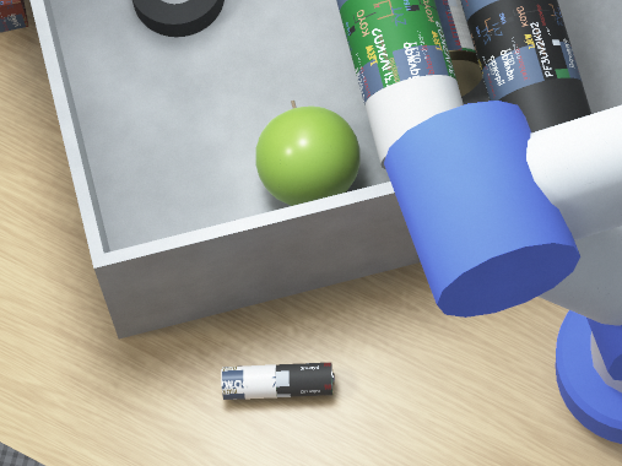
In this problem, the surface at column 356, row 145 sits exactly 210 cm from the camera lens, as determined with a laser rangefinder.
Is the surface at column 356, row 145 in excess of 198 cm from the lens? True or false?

true

